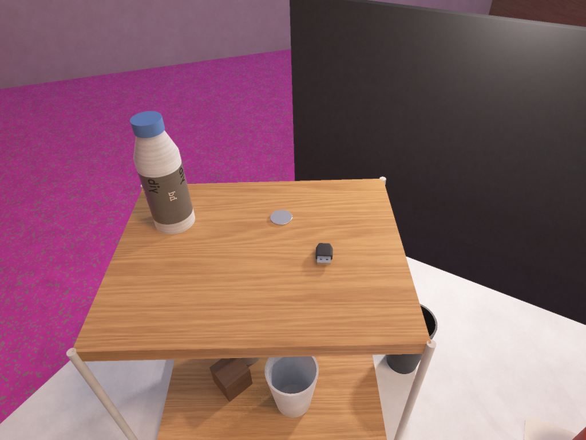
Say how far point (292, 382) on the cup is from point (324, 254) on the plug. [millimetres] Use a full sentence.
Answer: A straight line from point (292, 382) on the cup to point (324, 254) on the plug would be 278 mm long.
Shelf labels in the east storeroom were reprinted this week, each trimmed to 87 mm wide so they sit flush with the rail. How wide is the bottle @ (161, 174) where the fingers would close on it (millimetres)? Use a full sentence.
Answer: The true width of the bottle @ (161, 174) is 45 mm.
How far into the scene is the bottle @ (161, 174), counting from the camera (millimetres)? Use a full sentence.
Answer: The bottle @ (161, 174) sits 417 mm from the camera.
